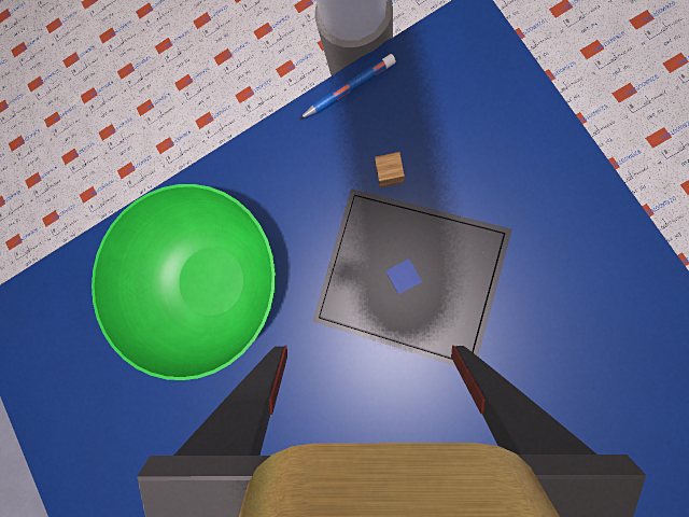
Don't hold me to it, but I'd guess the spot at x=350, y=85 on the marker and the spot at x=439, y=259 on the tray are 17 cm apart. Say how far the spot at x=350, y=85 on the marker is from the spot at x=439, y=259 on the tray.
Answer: 22.2 cm
